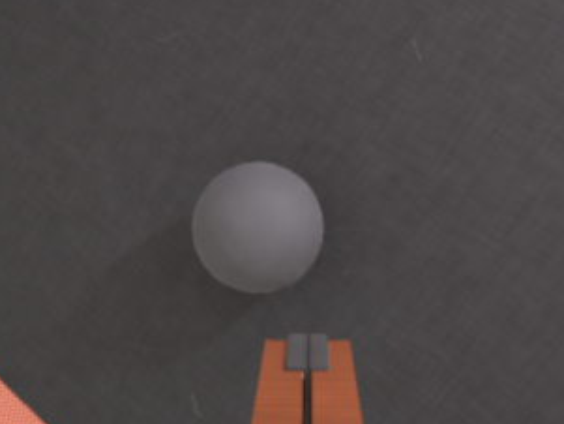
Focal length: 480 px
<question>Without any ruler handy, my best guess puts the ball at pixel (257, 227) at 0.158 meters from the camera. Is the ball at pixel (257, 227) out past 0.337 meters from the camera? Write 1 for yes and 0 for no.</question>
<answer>0</answer>
